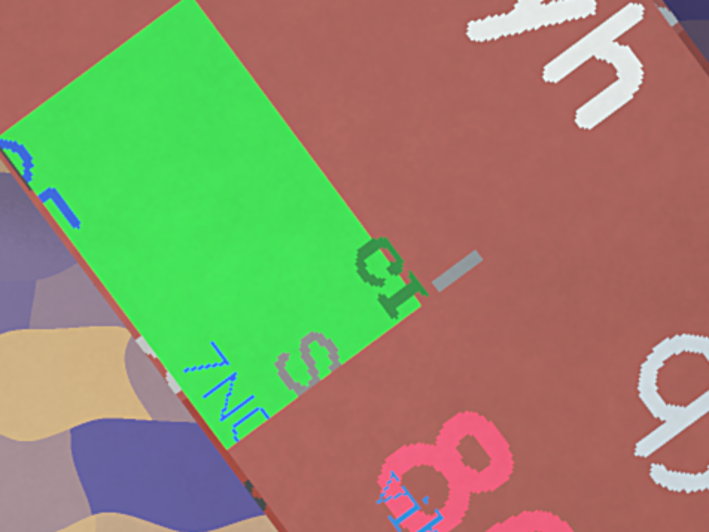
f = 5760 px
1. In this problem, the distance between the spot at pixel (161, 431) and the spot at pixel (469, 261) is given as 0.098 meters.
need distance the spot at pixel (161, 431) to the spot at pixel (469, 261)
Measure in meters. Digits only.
0.098
